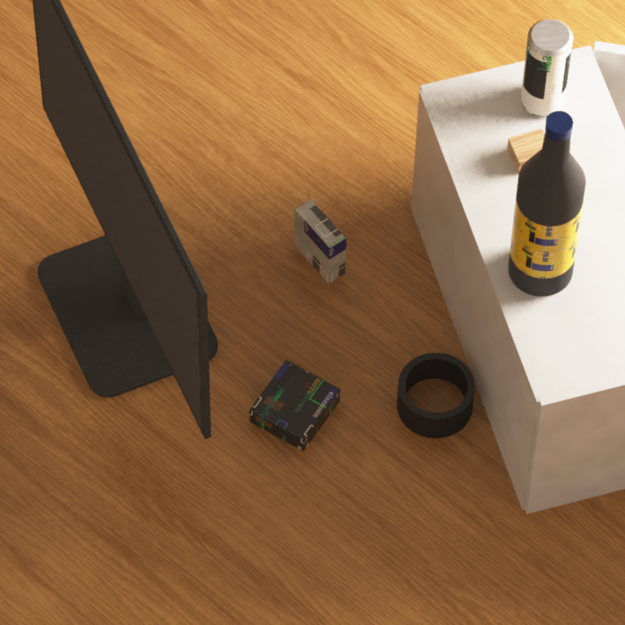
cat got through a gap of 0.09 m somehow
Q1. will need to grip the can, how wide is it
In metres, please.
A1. roughly 0.05 m

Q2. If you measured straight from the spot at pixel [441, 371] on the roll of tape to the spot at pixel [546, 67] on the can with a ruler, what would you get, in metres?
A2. Estimated: 0.42 m.

